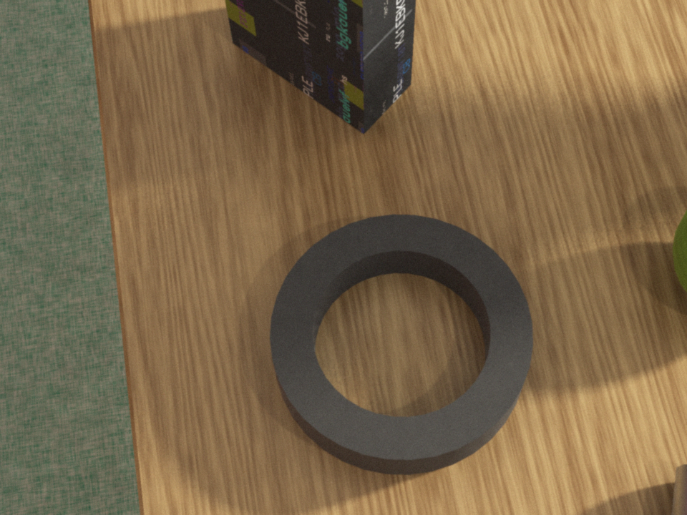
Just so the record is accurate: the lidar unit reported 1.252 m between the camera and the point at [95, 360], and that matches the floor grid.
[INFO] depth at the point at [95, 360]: 1.252 m.
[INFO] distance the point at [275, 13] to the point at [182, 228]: 0.108 m.
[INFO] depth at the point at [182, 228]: 0.532 m.
